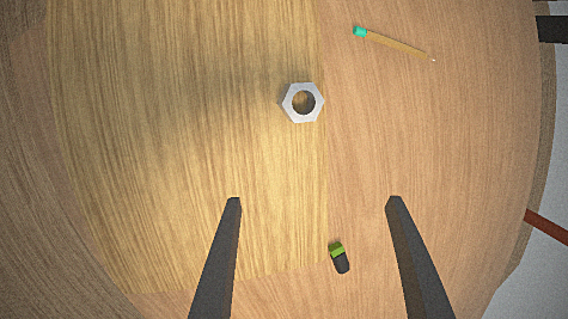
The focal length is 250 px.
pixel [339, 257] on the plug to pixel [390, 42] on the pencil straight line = 9.1 inches
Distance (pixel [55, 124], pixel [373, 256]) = 15.2 inches
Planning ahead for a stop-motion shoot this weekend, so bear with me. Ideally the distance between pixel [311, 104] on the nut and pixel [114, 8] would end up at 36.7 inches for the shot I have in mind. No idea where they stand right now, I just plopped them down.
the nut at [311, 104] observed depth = 8.2 inches
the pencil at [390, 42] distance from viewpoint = 8.4 inches
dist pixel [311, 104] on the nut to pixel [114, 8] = 7.4 inches
